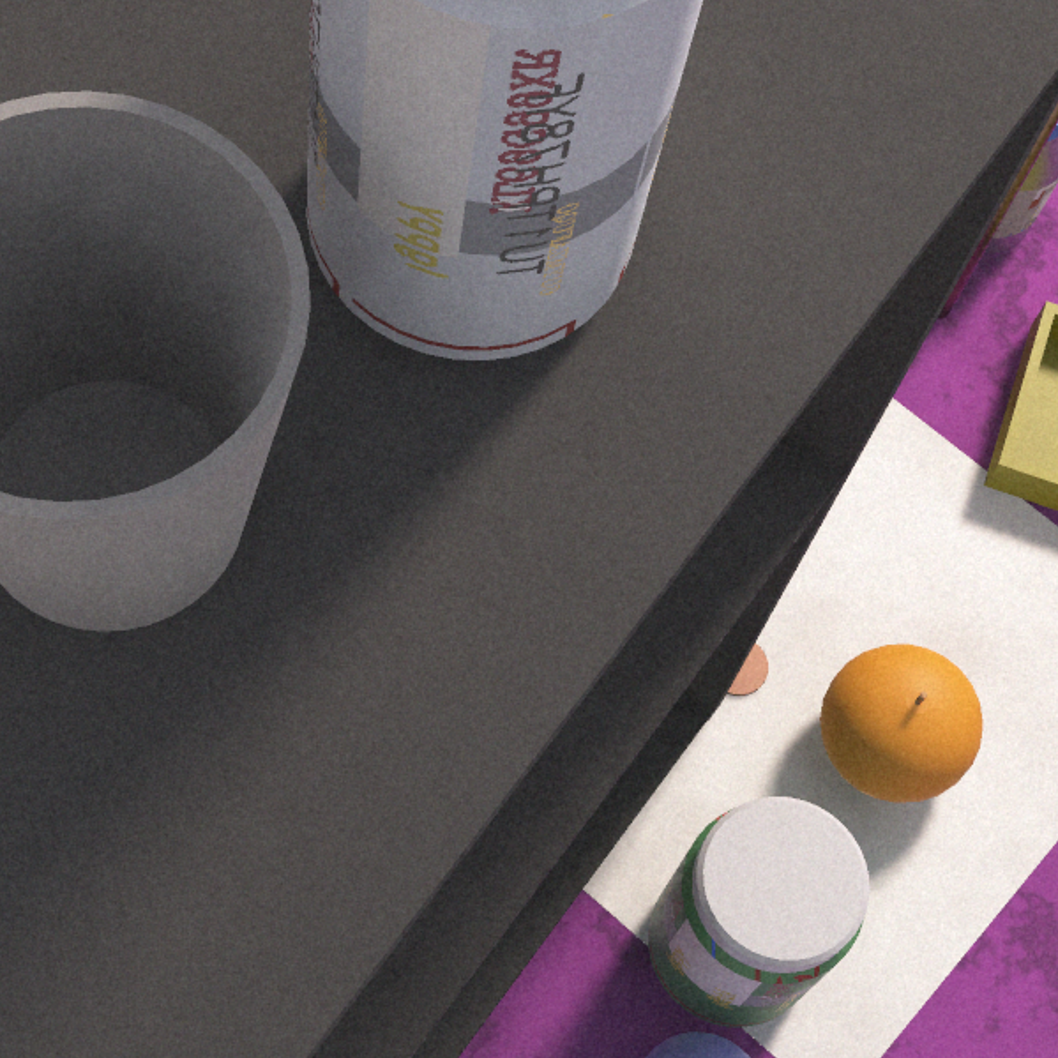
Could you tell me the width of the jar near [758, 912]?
Roughly 63 millimetres

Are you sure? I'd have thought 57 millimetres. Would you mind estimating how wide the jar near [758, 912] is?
Roughly 63 millimetres

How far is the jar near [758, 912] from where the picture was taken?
Roughly 880 millimetres

